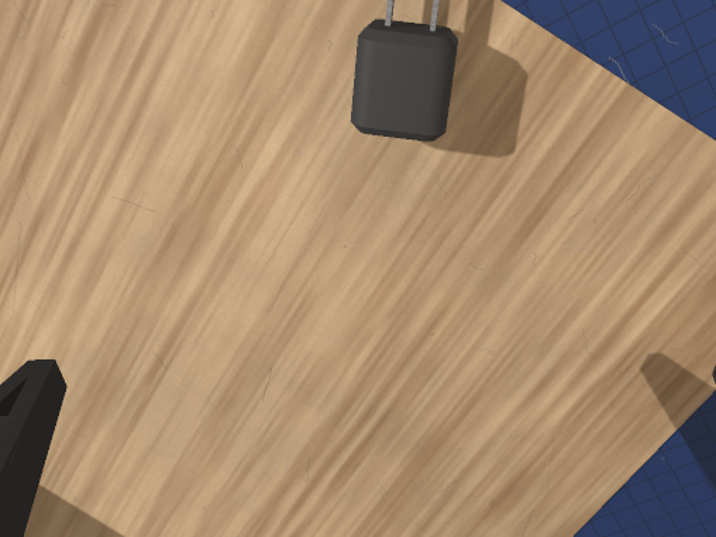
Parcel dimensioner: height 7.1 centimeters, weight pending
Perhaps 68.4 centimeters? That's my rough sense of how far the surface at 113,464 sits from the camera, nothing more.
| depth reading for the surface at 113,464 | 32.5 centimeters |
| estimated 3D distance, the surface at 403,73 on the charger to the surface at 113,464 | 20.3 centimeters |
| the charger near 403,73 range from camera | 21.7 centimeters |
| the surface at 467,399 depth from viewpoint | 29 centimeters |
